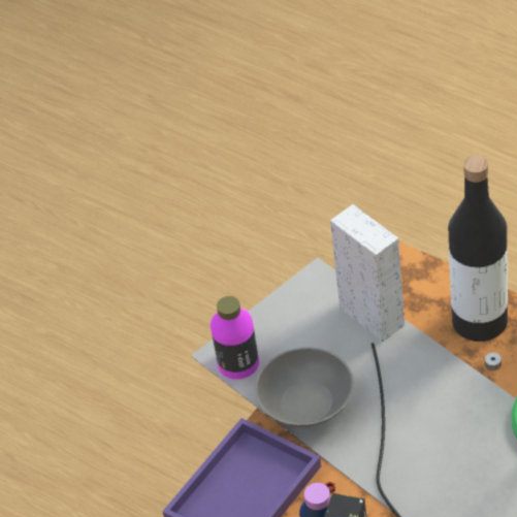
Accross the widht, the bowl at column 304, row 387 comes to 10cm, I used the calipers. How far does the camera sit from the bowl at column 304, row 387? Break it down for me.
Physical span: about 10.0 cm (your figure)
Edge pixels: (255, 386), (353, 386)
Span in pixels = 353 - 255 = 98 px
Focal length: about 1990 px
Distance from the camera = focal length * physical span / span in pixels = 1990 * 10.0 / 98 = 203.1 cm
